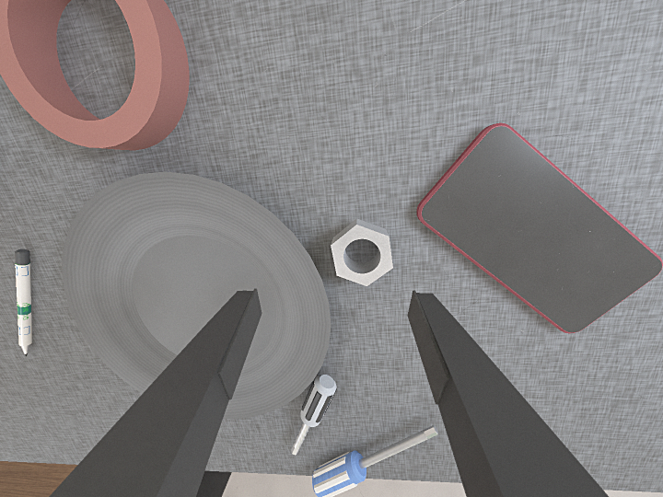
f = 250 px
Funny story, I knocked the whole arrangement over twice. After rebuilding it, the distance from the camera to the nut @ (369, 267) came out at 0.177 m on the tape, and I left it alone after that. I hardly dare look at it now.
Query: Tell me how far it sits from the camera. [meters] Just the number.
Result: 0.177
